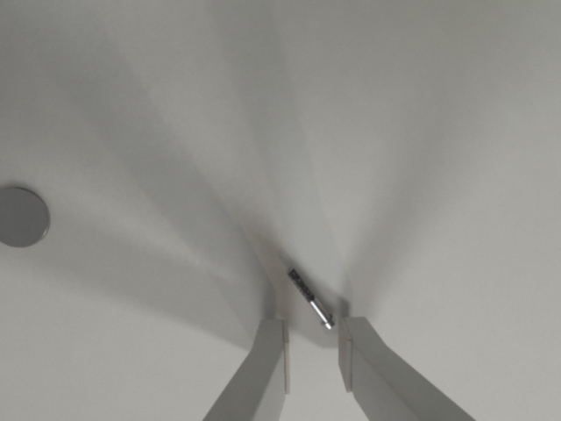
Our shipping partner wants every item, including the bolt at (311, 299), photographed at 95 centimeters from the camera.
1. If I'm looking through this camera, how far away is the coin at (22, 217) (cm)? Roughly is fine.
14 centimeters.
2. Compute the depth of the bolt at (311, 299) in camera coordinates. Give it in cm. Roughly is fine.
14 centimeters.
